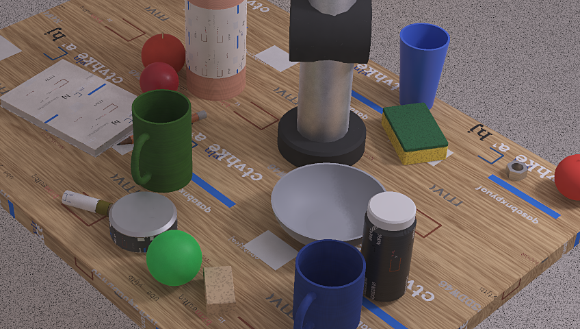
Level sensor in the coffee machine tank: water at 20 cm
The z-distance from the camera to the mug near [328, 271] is 137 cm.
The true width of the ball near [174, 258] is 6 cm.
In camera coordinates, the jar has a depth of 131 cm.
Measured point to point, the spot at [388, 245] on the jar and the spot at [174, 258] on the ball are 25 cm apart.
